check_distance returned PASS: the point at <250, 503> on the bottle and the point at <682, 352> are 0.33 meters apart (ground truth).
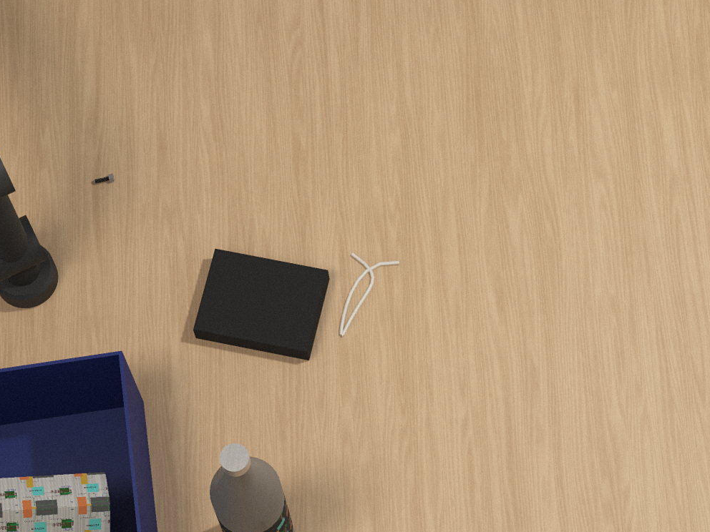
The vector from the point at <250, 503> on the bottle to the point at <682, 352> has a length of 0.33 meters.
